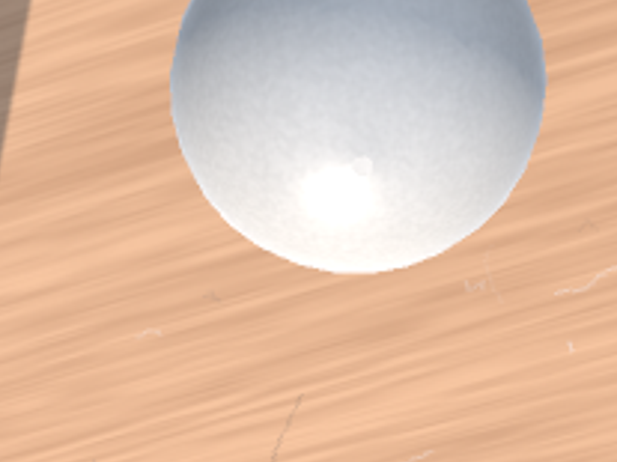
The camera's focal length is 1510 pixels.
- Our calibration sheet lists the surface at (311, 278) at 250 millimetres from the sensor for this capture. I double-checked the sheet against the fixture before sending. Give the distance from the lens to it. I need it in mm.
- 250 millimetres.
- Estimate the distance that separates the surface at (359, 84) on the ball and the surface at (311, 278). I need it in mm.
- 73 millimetres.
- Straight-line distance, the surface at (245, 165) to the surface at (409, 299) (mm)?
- 70 millimetres.
